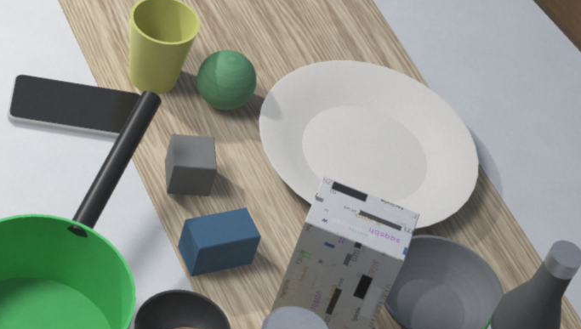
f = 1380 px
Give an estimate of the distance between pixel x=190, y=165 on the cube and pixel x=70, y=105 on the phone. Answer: About 0.16 m
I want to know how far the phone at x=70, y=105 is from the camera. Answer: About 1.49 m
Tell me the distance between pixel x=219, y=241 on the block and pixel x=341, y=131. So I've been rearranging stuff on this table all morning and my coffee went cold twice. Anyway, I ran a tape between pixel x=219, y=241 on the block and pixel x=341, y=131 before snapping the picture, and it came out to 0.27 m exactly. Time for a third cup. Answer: 0.27 m
